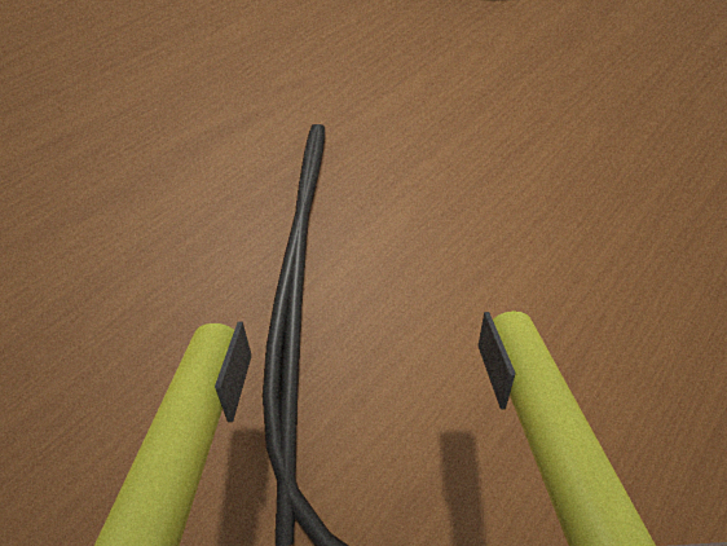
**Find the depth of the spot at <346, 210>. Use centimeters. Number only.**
18.4

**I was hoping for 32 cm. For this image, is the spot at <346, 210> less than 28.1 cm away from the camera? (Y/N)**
Y

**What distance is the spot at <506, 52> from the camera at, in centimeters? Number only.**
23.8

